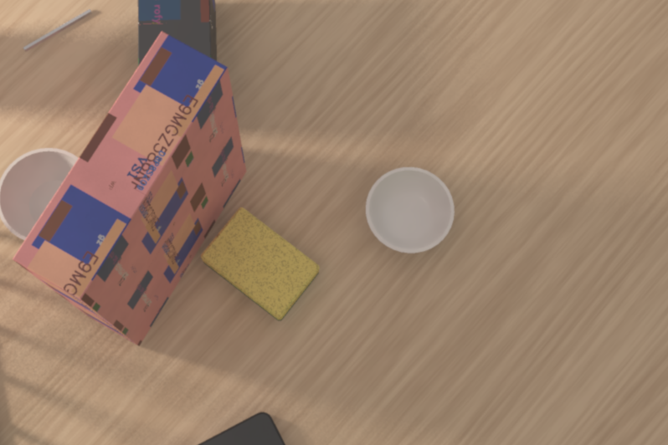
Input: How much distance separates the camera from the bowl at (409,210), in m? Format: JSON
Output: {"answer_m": 0.998}
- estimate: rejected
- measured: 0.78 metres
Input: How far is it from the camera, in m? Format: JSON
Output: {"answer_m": 0.78}
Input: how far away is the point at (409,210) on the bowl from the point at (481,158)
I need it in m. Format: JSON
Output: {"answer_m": 0.068}
